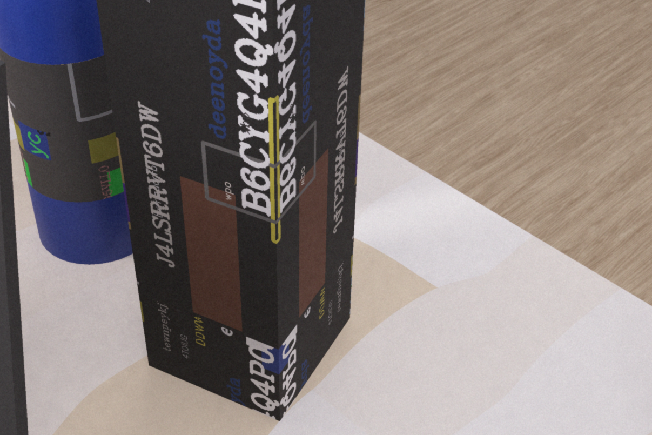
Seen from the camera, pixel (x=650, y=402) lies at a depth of 17.4 inches.
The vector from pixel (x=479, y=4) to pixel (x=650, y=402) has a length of 80.8 inches.
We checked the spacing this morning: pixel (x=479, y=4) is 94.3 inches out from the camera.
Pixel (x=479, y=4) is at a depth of 94.3 inches.
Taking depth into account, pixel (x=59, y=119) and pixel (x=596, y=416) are 10.4 inches apart.
